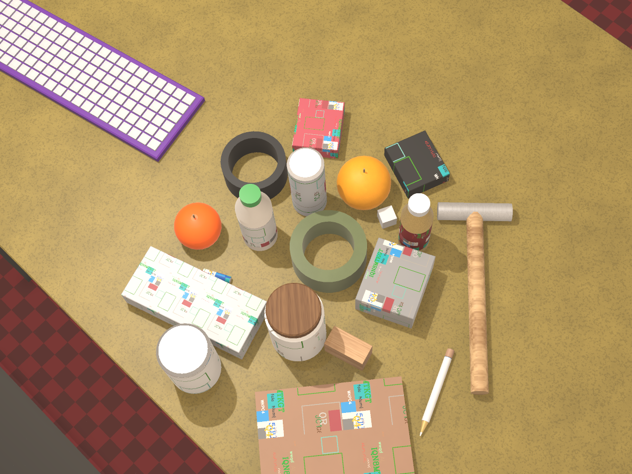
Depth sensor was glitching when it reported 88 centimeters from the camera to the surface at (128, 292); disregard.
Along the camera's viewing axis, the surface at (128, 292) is 134 centimeters out.
